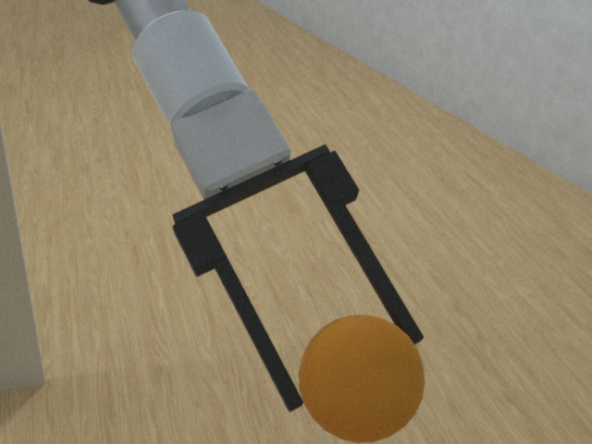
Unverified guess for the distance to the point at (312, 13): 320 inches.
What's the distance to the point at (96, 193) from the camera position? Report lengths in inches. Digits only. 106.2
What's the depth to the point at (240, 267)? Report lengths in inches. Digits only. 91.6
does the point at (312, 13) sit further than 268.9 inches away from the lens no
